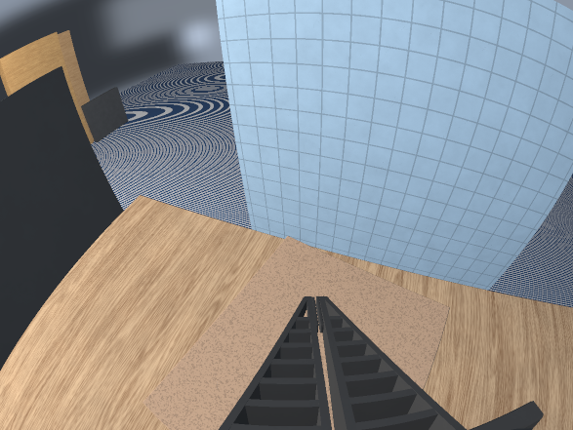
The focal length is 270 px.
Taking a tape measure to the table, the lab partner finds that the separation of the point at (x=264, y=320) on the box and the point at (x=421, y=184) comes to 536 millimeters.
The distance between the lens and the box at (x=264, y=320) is 225 millimeters.
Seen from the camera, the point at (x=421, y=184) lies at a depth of 596 millimeters.
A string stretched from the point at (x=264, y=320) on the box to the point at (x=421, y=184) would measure 536 millimeters.
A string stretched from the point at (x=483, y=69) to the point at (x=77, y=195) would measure 832 millimeters.
